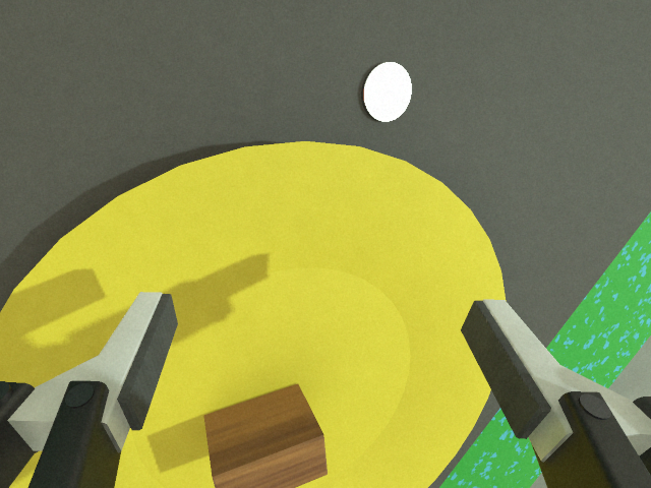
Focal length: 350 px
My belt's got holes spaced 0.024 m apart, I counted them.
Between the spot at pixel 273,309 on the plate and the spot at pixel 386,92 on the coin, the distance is 0.094 m.
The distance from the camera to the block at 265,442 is 0.13 m.
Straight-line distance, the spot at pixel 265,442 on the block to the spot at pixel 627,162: 0.231 m.
